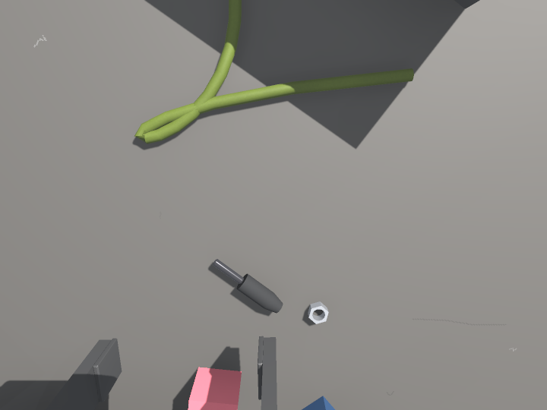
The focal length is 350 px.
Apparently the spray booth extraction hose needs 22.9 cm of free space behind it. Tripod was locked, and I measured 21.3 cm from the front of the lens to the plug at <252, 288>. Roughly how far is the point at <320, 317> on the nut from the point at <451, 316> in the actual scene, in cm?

roughly 8.8 cm

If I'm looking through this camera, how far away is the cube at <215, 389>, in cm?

roughly 21.9 cm

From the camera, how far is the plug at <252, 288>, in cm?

21.3 cm

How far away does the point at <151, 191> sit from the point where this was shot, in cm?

roughly 21 cm

